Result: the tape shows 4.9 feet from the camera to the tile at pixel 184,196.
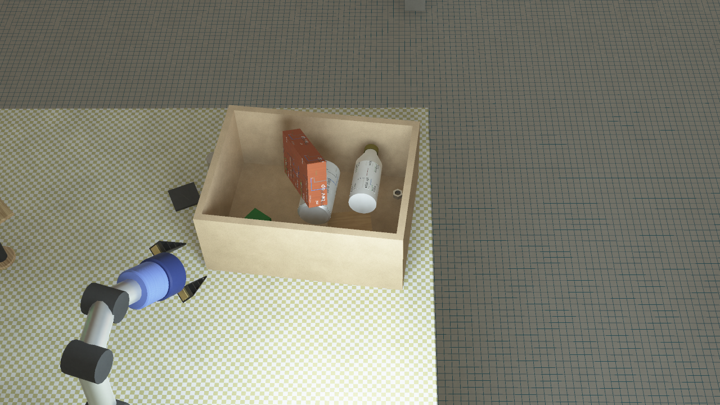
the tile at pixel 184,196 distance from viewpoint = 4.9 feet
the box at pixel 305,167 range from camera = 4.3 feet
